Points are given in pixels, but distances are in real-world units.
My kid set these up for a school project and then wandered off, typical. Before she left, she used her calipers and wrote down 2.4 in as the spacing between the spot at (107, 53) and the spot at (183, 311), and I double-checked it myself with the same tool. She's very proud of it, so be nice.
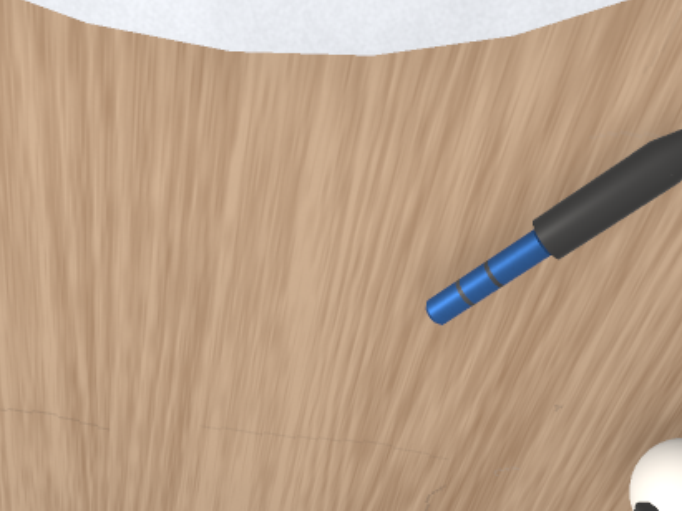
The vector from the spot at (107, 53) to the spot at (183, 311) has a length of 2.4 in.
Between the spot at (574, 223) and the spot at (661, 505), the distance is 3 in.
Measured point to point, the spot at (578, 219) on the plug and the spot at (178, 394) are 4.2 in apart.
